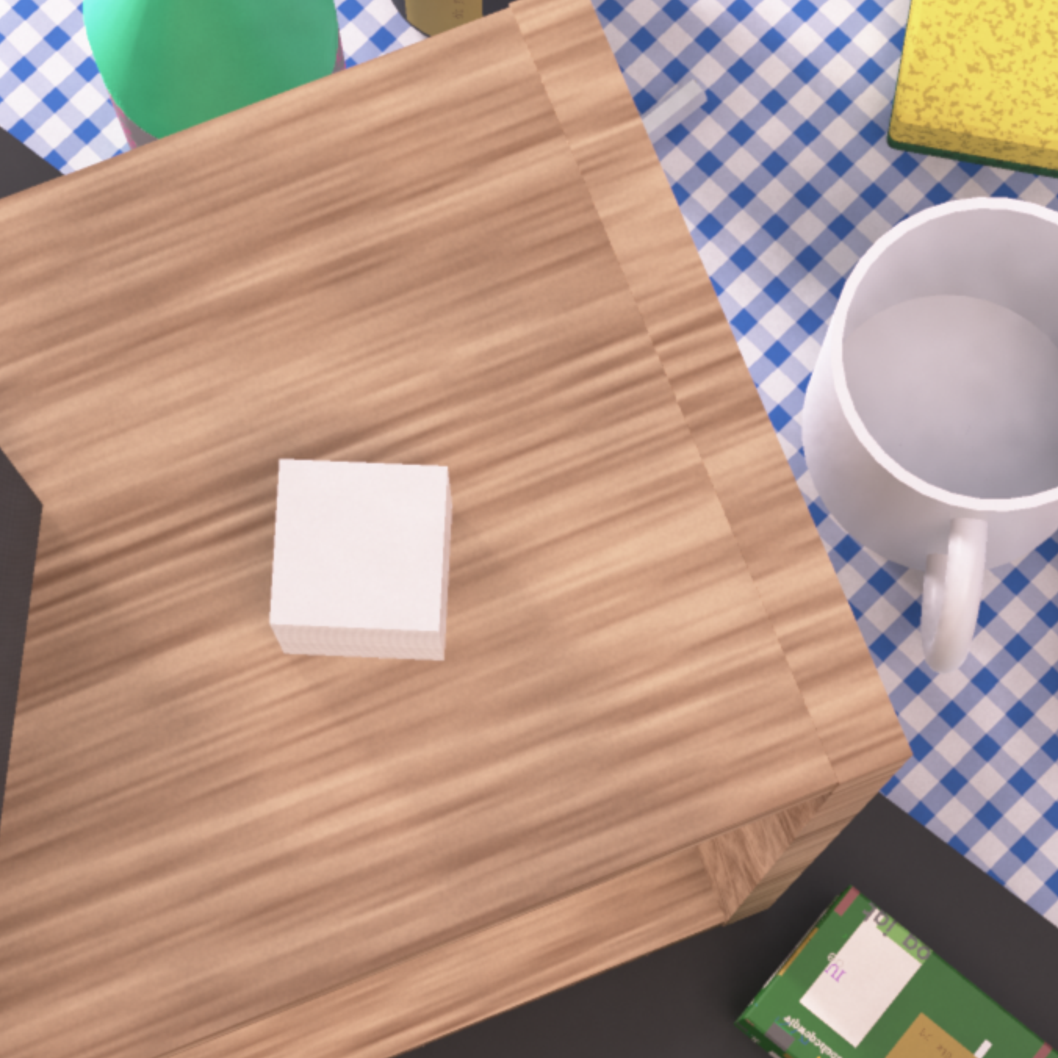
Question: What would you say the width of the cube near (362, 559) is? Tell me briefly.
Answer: Somewhere near 2.9 centimeters.

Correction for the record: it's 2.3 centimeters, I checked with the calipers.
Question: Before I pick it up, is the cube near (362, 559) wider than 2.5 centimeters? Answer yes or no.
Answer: no

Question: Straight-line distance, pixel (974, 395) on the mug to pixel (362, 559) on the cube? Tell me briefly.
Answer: Straight line: 30.8 centimeters.

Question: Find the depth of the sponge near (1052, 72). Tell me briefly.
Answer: Depth: 65 centimeters.

